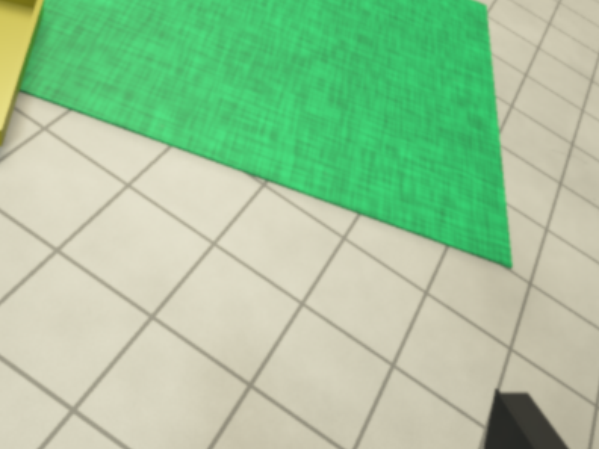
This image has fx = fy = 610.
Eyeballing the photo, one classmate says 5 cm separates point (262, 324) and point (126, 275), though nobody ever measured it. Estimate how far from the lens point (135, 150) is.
The depth is 28.3 cm.
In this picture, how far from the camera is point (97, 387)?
The depth is 21.1 cm.
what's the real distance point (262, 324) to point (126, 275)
About 6 cm.
